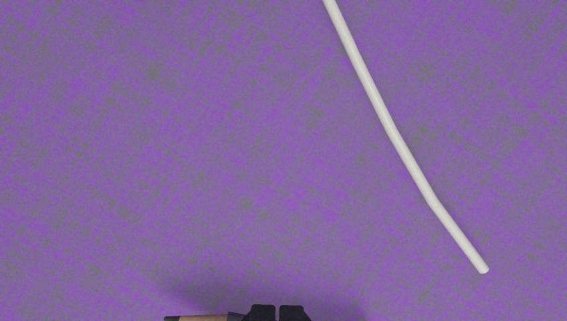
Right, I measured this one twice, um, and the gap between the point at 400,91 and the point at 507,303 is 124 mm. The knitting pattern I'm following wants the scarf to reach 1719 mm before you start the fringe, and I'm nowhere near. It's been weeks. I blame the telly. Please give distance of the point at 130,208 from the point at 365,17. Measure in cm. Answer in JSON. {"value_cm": 14.4}
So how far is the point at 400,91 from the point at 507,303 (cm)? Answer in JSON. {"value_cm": 12.4}
